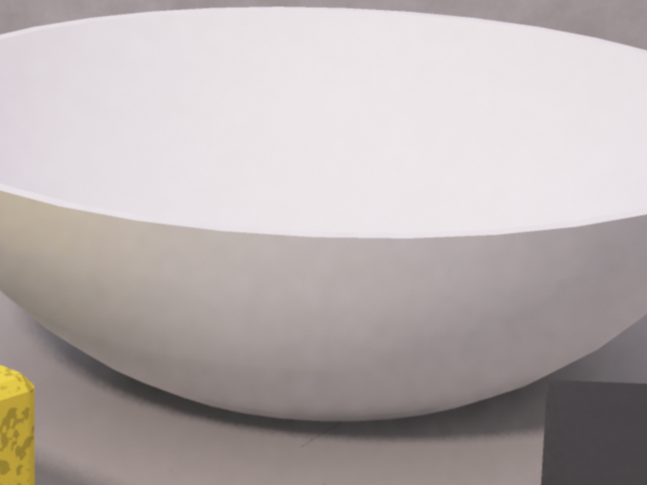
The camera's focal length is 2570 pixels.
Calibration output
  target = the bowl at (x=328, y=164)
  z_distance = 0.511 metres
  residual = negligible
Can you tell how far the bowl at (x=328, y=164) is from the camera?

The stated value is 0.511 metres.

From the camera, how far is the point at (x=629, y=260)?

The camera is 0.395 metres from the point at (x=629, y=260).

